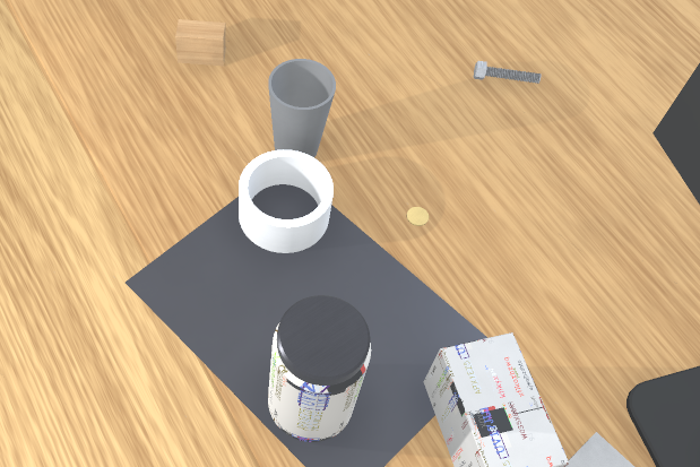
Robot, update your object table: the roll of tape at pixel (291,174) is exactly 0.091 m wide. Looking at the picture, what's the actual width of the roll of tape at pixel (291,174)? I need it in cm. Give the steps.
Real size = 9.1 cm (given)
No estimate is needed, so the answer is 9.1 cm.
